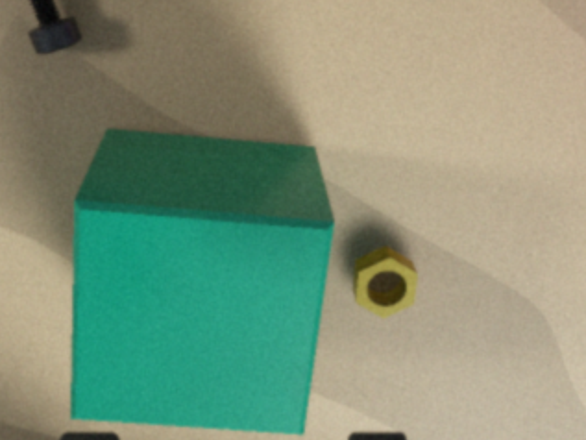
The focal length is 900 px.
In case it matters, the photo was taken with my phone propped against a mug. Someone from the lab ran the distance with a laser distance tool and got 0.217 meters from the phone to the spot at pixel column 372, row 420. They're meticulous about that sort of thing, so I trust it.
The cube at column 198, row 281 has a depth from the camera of 0.152 meters.
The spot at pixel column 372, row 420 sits 0.217 meters from the camera.
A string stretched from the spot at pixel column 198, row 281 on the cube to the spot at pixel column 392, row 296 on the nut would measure 0.062 meters.
